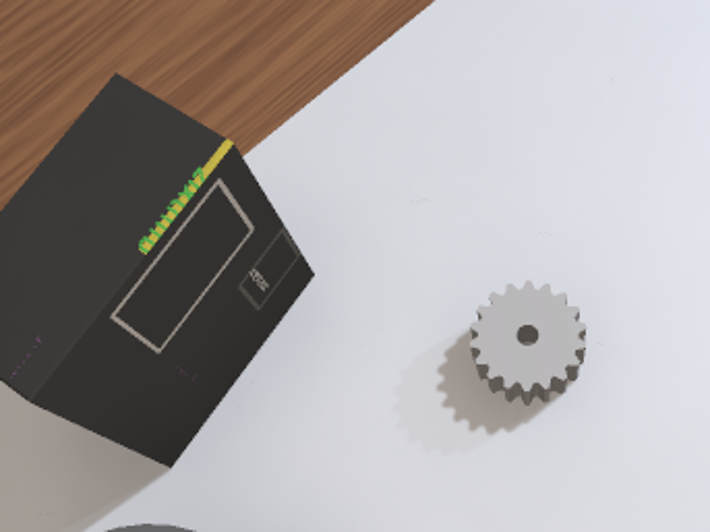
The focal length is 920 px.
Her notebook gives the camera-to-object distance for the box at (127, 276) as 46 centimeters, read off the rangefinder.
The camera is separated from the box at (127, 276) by 46 centimeters.
